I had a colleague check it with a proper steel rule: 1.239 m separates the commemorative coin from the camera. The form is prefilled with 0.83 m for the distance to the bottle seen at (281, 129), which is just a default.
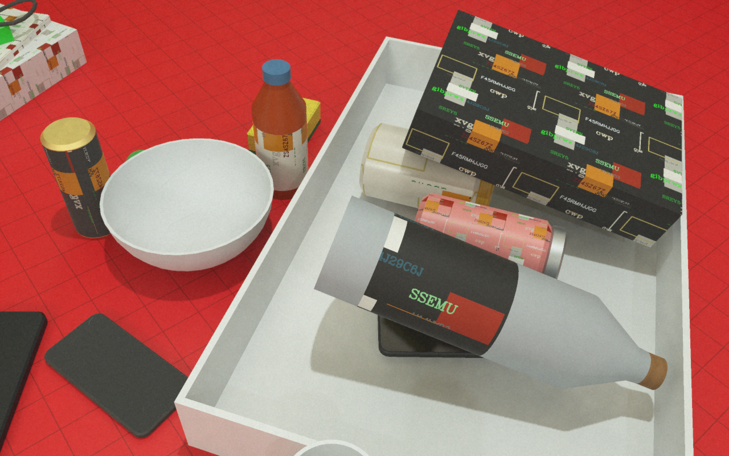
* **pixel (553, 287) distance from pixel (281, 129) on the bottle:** 0.34 m
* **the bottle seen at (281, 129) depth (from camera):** 0.728 m
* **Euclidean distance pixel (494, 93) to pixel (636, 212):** 0.192 m
